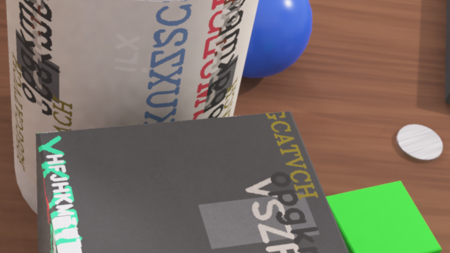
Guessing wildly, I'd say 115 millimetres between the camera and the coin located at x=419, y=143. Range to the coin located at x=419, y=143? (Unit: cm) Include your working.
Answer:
Real size ≈ 1.8 cm
Edge pixels: (398, 133), (440, 153)
Apparent size = √((440 - 398)² + (153 - 133)²) = 47 px
Focal length ≈ 900 px
Depth = focal length × real size / apparent size = 900 × 1.8 / 47 = 34.5 cm
